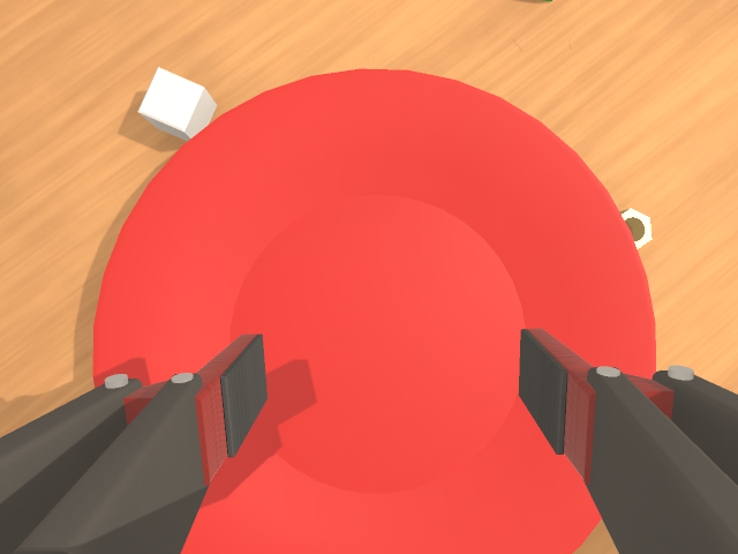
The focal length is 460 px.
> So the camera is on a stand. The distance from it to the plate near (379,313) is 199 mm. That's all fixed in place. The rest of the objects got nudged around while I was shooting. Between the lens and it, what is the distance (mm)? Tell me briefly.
199 mm.
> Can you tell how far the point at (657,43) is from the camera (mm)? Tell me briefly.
213 mm from the camera.
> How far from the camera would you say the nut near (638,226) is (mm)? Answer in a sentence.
The depth is 205 mm.
